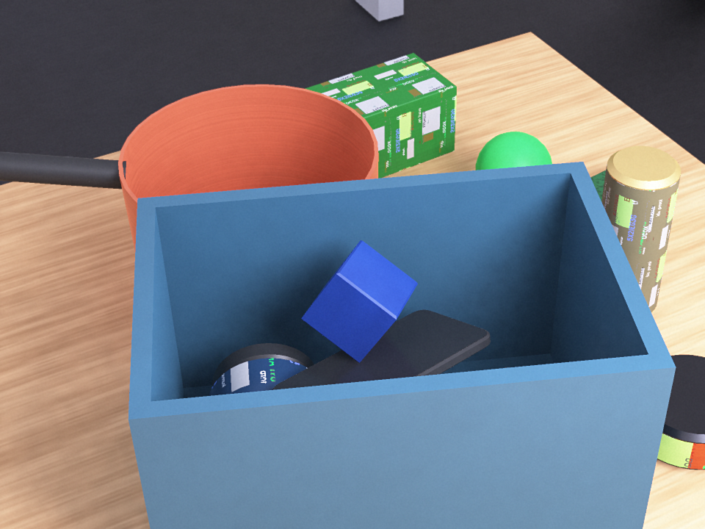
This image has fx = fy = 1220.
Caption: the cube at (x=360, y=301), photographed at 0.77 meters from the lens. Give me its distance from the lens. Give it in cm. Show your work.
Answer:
Distance = 77.0 cm (from the question)
No estimate is needed, so the answer is 77.0 cm.
